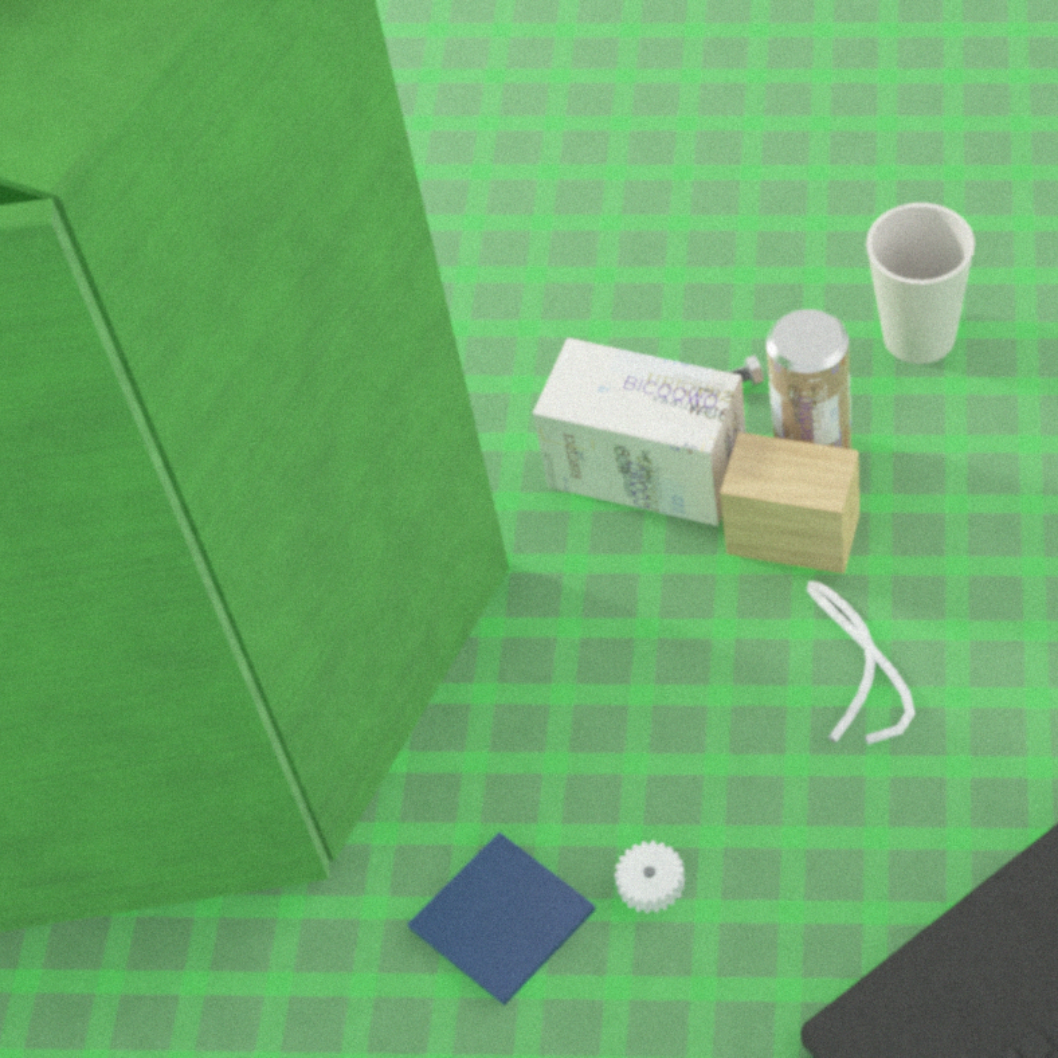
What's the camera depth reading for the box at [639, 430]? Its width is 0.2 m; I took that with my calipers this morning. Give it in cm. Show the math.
Actual size = 20.0 cm (given)
Edge pixels: (536, 406), (732, 451)
Size in the image = sqrt((732 - 536)**2 + (451 - 406)**2) = 201 px
Focal length ~ 2430 px
Depth = focal length * actual size / size in the image = 2430 * 20.0 / 201 = 241.8 cm
